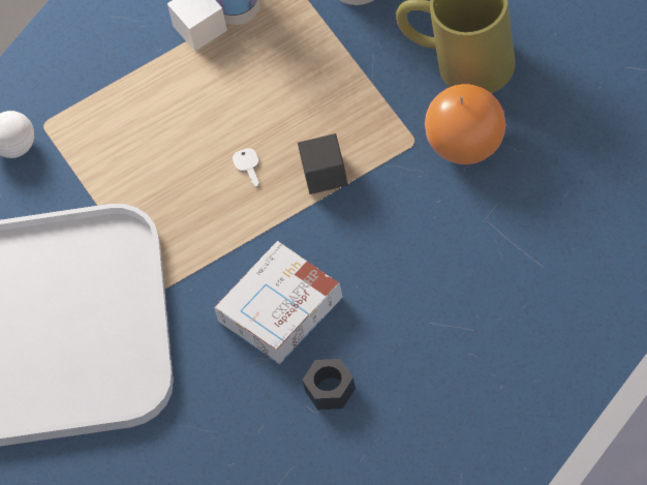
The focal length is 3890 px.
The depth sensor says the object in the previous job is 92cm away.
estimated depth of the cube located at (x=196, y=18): 357cm
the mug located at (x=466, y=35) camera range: 344cm
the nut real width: 4cm
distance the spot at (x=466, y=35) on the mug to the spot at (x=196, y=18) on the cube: 27cm
